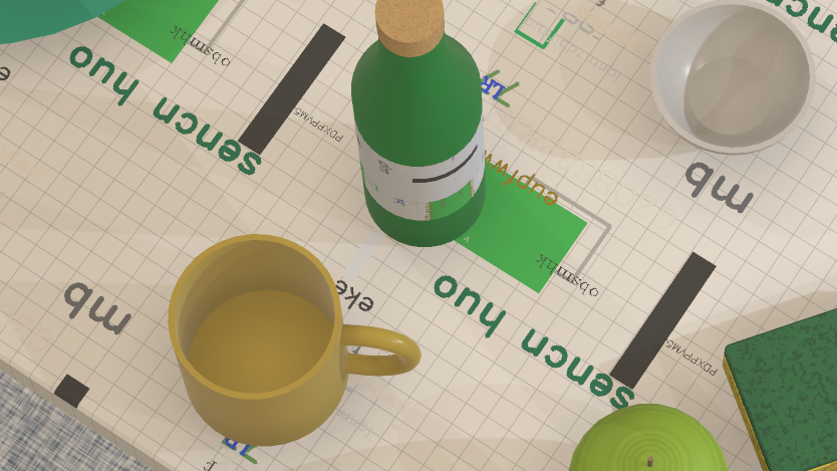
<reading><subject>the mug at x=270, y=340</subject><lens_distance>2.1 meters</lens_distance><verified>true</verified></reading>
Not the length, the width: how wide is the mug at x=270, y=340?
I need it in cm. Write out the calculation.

Depth: about 210.0 cm, as given
Opposite edges: (185, 386), (336, 292)
Apparent size = sqrt((336 - 185)^2 + (386 - 292)^2) = 178 px
Focal length: about 3820 px
Actual size = depth * apparent size / focal length = 210.0 * 178 / 3820 = 9.8 cm
